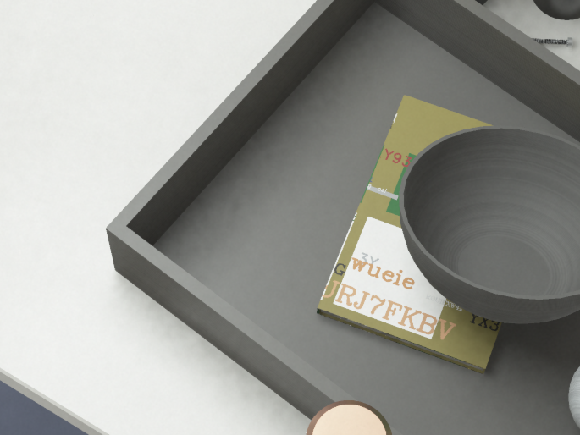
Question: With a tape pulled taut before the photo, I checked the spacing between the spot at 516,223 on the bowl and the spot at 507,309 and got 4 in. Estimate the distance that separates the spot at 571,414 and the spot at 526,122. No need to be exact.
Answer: Straight line: 7 in.

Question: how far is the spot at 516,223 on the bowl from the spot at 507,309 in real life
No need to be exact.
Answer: That's given as 4 in.

